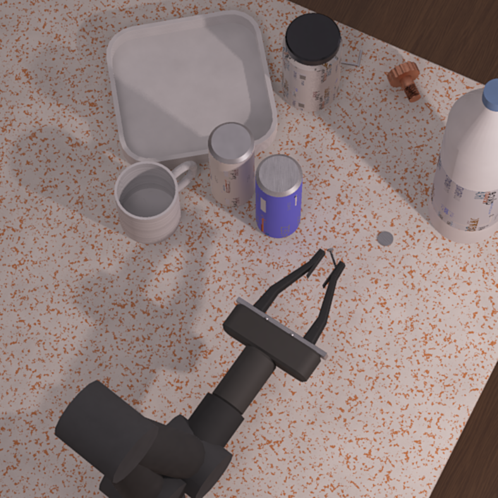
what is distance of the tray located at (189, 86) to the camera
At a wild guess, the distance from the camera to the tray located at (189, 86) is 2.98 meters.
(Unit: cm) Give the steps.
Real span ≈ 19.4 cm
Endpoints: (114, 103), (269, 77)
Apparent span = √((269 − 114)² + (103 − 77)²) = 157 px
Focal length ≈ 1740 px
Distance from the camera = focal length × real span ÷ apparent span = 1740 × 19.4 ÷ 157 = 215.0 cm
